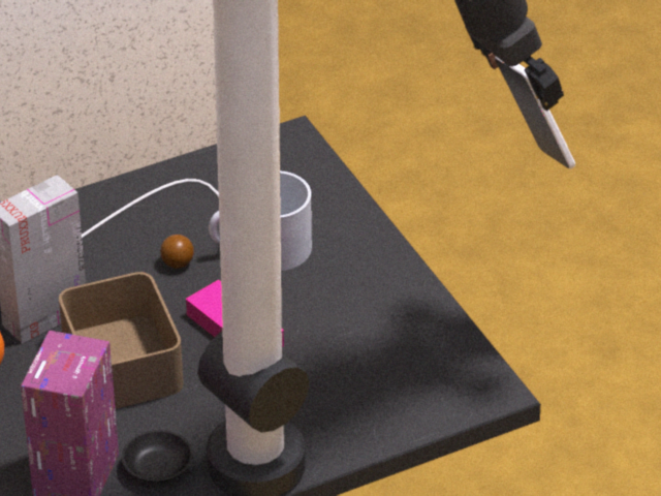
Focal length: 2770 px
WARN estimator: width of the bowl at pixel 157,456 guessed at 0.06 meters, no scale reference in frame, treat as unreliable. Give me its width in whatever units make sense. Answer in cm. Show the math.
Distance ~ 302.4 cm
Endpoints: (122, 456), (192, 456)
Apparent size = 192 - 122 = 70 px
True size = distance * apparent size / focal length = 302.4 * 70 / 2770 = 7.6 cm
